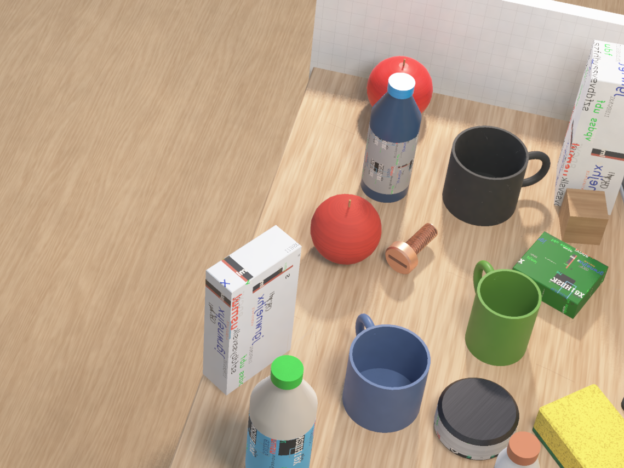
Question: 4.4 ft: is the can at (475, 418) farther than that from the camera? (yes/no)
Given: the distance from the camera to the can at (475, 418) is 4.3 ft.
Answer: No

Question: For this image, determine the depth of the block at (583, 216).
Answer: The camera is 4.9 ft from the block at (583, 216).

